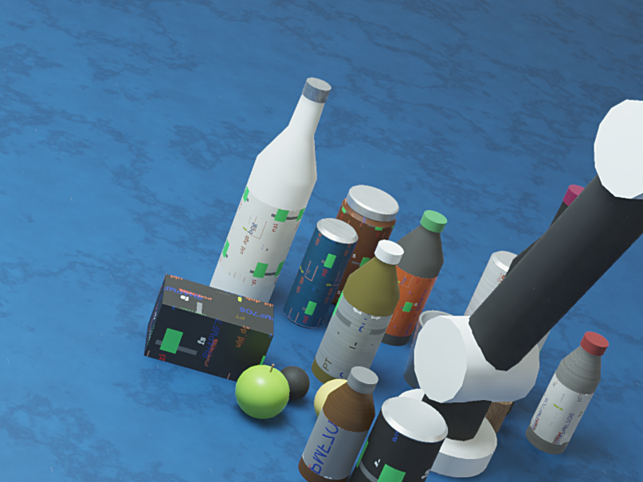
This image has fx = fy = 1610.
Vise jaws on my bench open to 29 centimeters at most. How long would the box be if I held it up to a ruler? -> About 14 centimeters
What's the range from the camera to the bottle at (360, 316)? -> About 185 centimeters
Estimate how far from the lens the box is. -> About 181 centimeters
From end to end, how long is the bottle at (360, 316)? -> About 18 centimeters
